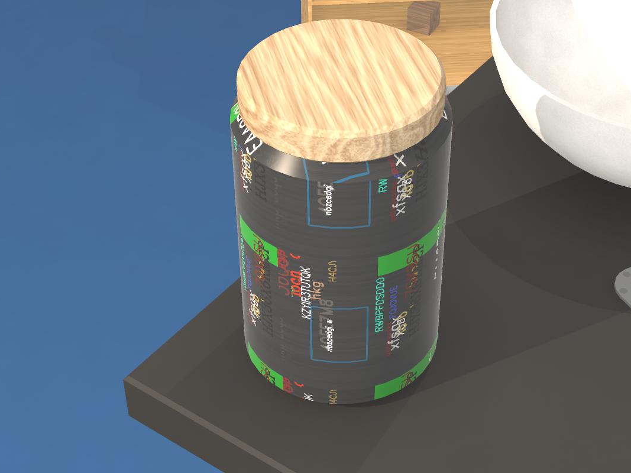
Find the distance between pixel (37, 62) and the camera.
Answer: approx. 89.1in
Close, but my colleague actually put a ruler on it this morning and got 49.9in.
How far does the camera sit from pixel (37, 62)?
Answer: 49.9in
